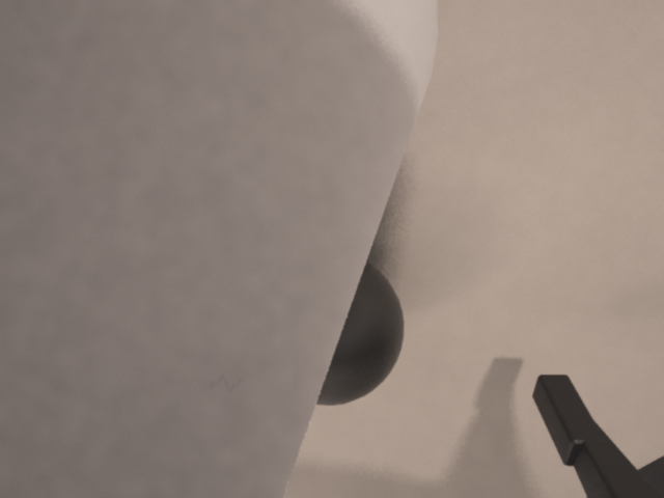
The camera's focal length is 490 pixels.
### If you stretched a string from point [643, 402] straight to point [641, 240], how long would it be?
57 mm

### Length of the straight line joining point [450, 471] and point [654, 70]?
152 mm

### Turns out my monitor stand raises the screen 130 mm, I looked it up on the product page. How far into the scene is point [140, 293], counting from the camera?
17 mm

